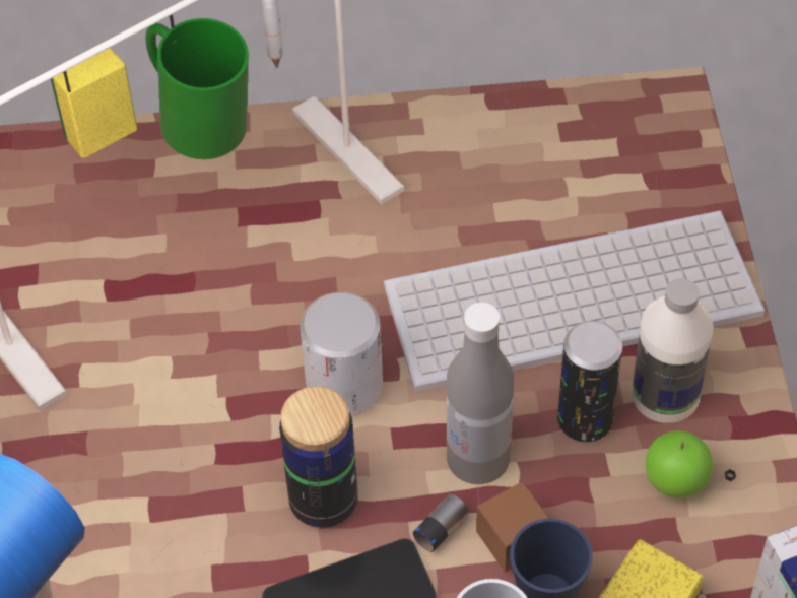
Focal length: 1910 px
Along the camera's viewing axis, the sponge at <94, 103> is 5.6 ft out.
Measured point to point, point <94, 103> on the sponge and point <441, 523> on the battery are 1.6 ft apart.
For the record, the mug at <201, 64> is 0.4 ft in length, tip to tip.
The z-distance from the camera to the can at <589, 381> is 5.3 ft.
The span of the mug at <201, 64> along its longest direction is 0.4 ft.
